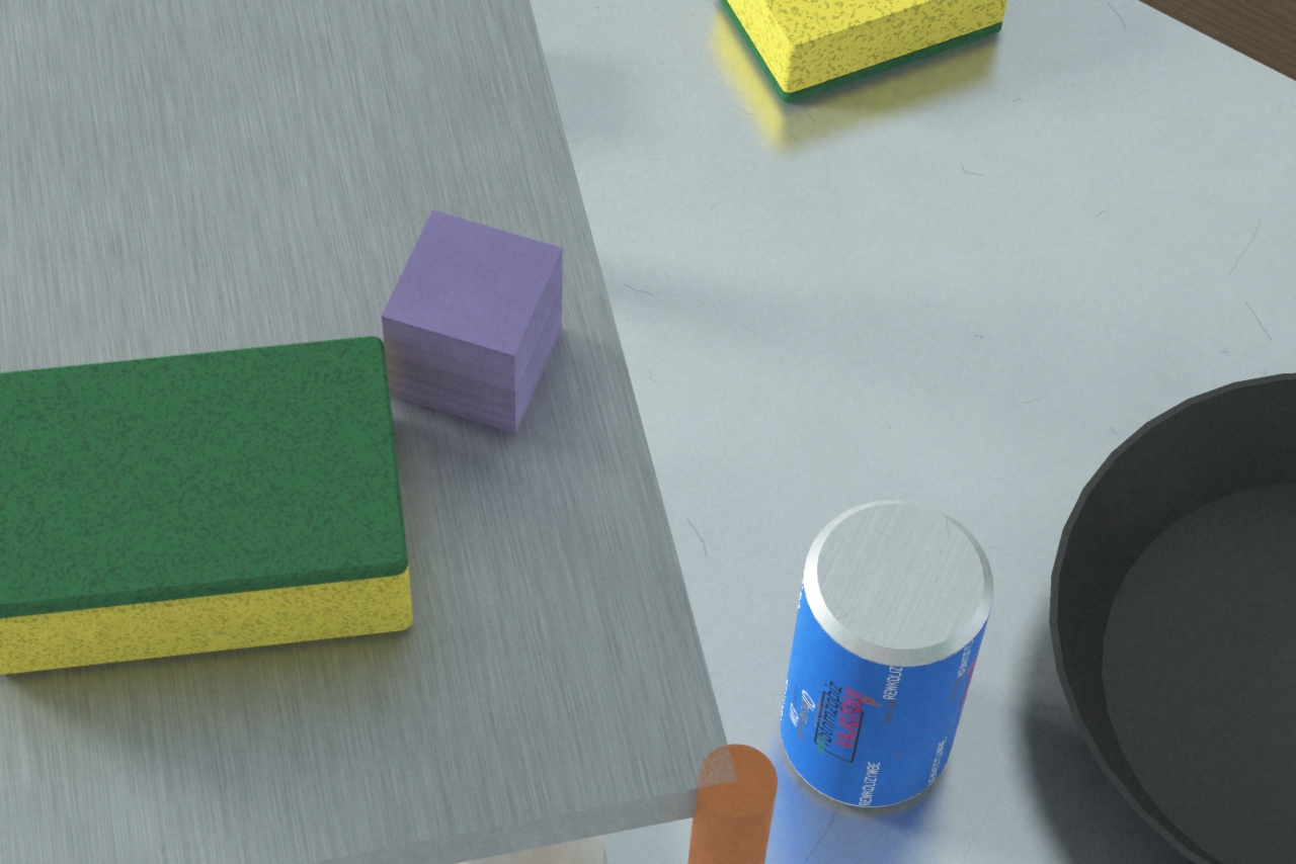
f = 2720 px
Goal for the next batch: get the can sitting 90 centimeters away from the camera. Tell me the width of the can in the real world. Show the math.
Distance from the camera ≈ 95.6 cm
Edges: (792, 638), (973, 668)
Size in pixels = √((973 - 792)² + (668 - 638)²) = 183 px
Actual size = distance from the camera · size in pixels / focal length = 95.6 · 183 / 2720 = 6.4 cm
